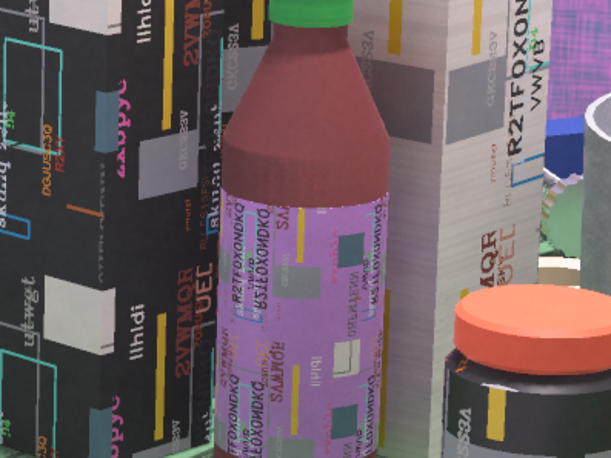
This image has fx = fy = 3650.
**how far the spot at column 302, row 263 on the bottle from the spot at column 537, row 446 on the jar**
Measured in 3D, the distance from the spot at column 302, row 263 on the bottle to the spot at column 537, row 446 on the jar is 14.5 cm.

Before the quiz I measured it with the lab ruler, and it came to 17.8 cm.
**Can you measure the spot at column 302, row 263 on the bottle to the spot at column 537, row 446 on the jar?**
The direct distance between the spot at column 302, row 263 on the bottle and the spot at column 537, row 446 on the jar works out to 17.8 cm.

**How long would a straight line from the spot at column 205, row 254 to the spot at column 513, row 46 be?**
The 3D distance between the spot at column 205, row 254 and the spot at column 513, row 46 comes to 16.9 cm.

